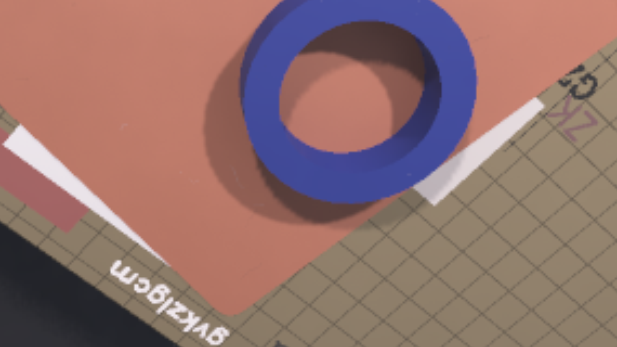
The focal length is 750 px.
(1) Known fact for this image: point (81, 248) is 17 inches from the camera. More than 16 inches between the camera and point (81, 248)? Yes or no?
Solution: Yes.
